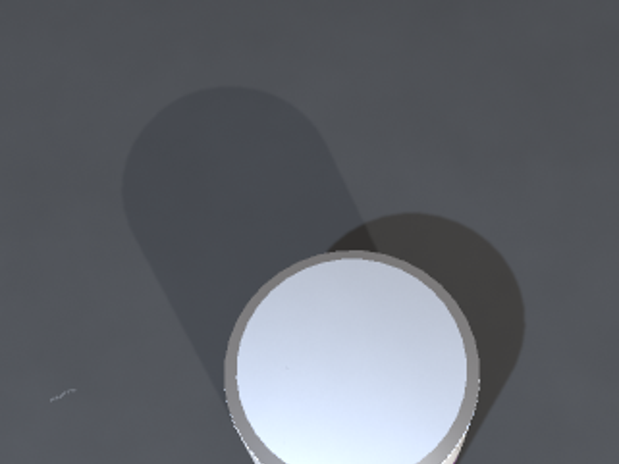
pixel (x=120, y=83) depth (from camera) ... 20.9 inches
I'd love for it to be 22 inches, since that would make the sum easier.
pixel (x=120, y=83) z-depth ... 20.9 inches
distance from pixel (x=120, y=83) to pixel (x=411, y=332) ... 8.1 inches
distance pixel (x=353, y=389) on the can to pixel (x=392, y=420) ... 0.6 inches
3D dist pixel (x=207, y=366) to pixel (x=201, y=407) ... 0.6 inches
